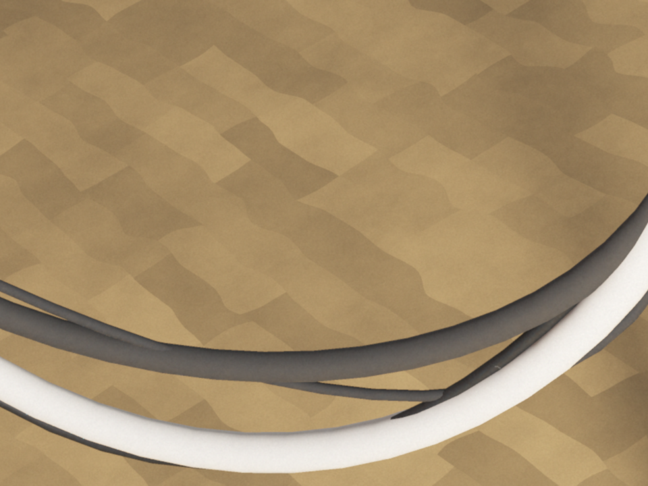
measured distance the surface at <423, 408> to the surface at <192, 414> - 472 mm
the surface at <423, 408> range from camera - 778 mm
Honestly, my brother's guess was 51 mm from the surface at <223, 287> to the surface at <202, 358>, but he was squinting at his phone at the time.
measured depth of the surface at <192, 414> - 1241 mm
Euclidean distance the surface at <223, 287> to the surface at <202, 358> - 518 mm
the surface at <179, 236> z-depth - 1359 mm
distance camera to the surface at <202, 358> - 797 mm
